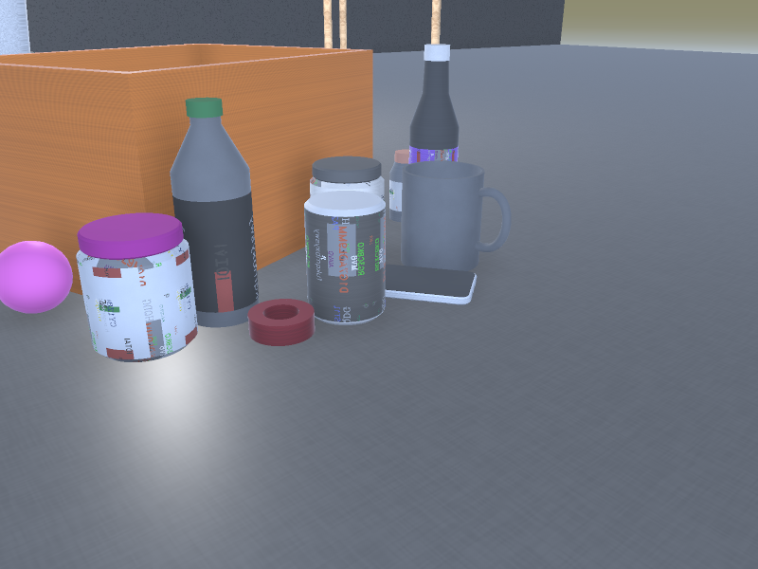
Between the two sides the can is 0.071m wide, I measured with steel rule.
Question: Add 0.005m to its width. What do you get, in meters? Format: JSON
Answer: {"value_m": 0.076}

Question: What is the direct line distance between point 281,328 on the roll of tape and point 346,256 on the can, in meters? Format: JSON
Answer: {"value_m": 0.084}

